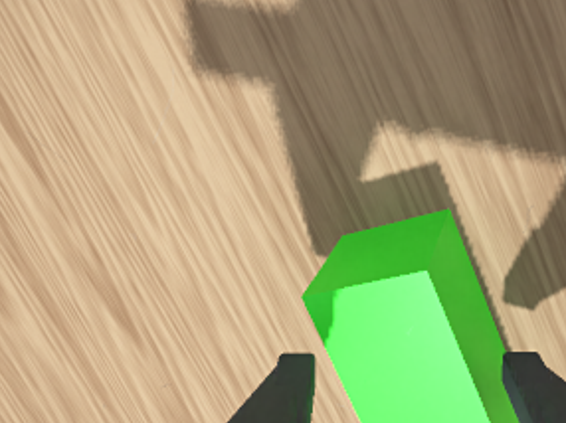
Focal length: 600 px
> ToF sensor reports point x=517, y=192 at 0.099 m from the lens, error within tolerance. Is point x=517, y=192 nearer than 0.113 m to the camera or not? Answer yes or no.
Yes
